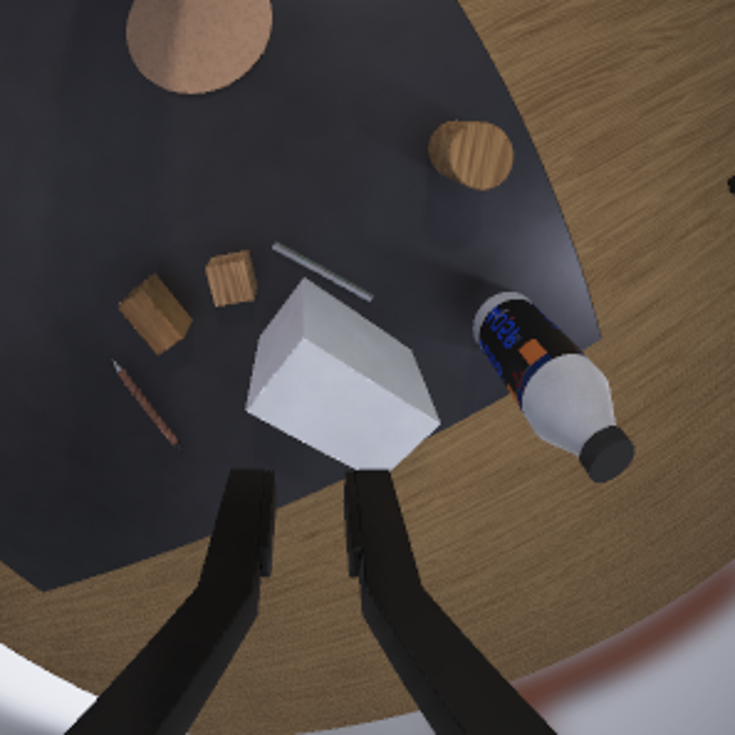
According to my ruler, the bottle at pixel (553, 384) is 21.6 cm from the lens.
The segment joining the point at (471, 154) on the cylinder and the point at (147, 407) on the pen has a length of 27.6 cm.
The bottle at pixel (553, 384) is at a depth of 21.6 cm.
